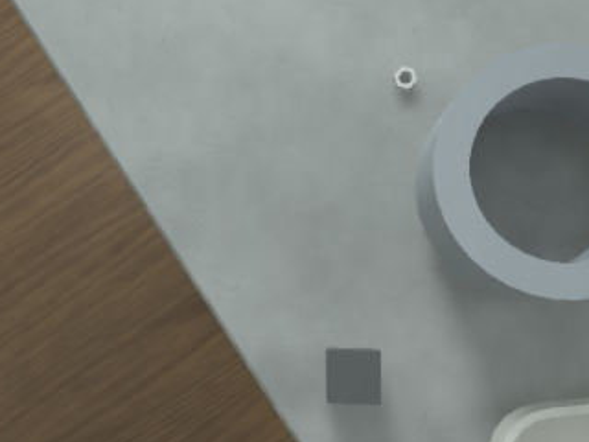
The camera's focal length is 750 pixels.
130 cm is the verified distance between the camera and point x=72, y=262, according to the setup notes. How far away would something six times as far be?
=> Going by the figure you gave, it's 780 cm.
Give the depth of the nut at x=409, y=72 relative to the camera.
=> The nut at x=409, y=72 is at a depth of 36 cm.
